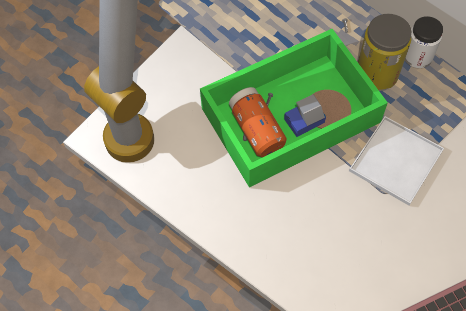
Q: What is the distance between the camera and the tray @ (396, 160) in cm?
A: Measured from the camera, the tray @ (396, 160) is 136 cm away.
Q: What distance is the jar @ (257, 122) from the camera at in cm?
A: In camera coordinates, the jar @ (257, 122) has a depth of 132 cm.
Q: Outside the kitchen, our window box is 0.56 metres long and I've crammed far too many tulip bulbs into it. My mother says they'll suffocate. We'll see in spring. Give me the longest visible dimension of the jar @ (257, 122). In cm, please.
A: The span of the jar @ (257, 122) along its longest direction is 13 cm.
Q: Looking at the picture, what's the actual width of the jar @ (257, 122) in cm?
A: Edge to edge, the jar @ (257, 122) spans 6 cm.
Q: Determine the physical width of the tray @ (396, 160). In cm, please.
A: In reality, the tray @ (396, 160) is 13 cm wide.
